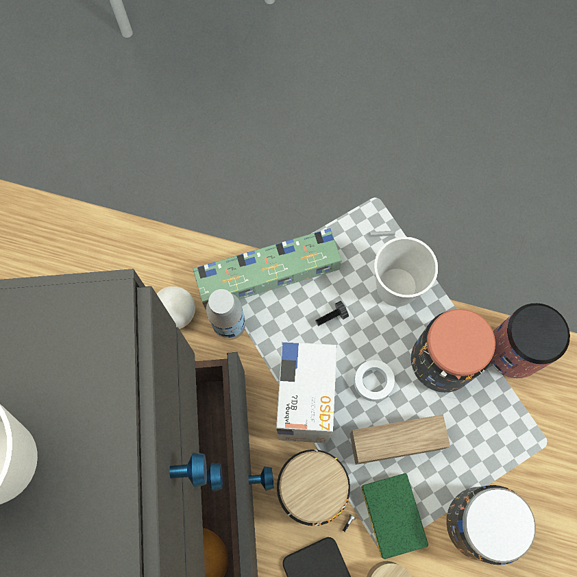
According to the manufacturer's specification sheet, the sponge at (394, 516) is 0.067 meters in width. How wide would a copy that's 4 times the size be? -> That would be 0.268 meters.
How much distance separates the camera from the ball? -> 1.126 meters.
